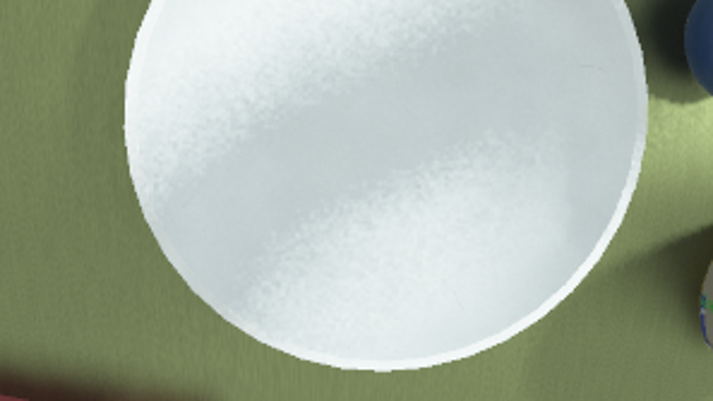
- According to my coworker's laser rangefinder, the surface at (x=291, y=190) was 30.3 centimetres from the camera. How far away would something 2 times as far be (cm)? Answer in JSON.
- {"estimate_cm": 60.6}
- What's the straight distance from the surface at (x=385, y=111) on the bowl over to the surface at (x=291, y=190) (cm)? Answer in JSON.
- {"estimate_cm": 4.7}
